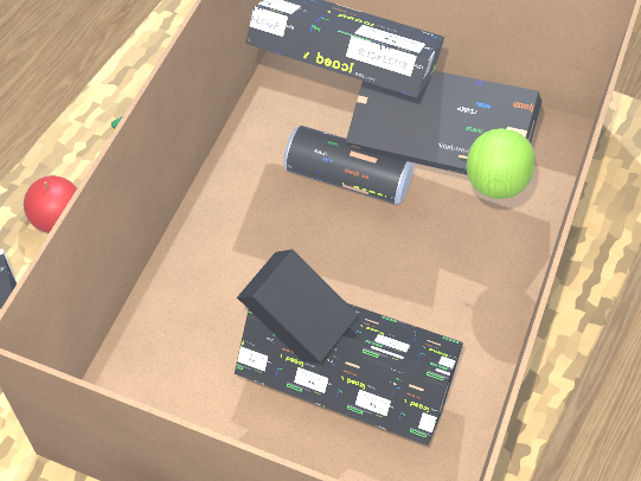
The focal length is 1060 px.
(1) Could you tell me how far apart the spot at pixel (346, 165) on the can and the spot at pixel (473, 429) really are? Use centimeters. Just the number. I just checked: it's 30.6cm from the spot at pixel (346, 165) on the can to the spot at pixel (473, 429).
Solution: 30.6
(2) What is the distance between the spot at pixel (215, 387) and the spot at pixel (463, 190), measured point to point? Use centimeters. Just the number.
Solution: 35.6
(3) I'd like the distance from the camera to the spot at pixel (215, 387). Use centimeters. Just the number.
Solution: 104.4
